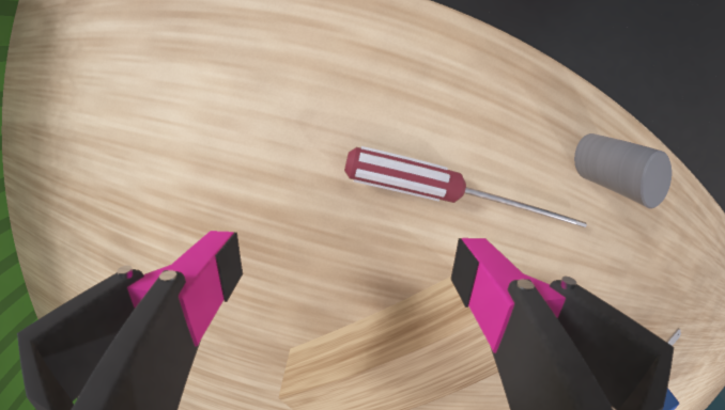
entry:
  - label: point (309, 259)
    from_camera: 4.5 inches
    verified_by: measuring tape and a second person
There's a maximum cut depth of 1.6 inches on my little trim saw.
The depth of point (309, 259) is 4.5 inches.
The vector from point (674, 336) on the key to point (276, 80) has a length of 13.6 inches.
